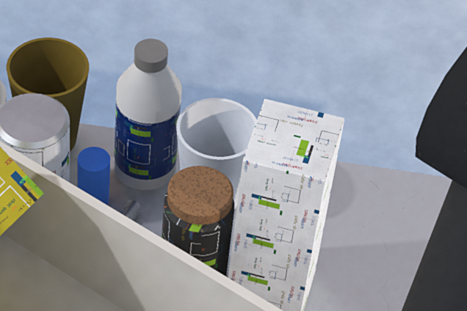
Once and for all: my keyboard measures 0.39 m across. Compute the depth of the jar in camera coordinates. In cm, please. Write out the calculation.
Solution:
Actual size ≈ 5.8 cm
Edges: (163, 214), (232, 223)
Size in the image = sqrt((232 - 163)^2 + (223 - 214)^2) = 70 px
Focal length ≈ 1630 px
Depth = focal length * actual size / size in the image = 1630 * 5.8 / 70 = 135.1 cm
